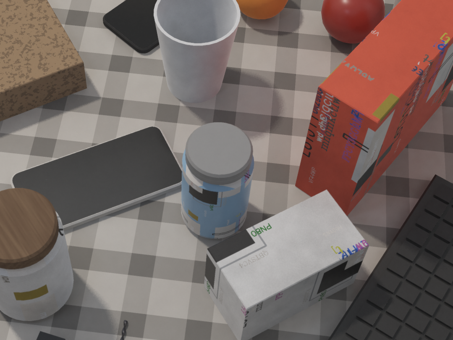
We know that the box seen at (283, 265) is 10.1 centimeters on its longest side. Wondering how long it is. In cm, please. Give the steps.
Physical span ≈ 10.1 cm (given)
Answer: 10.1 cm
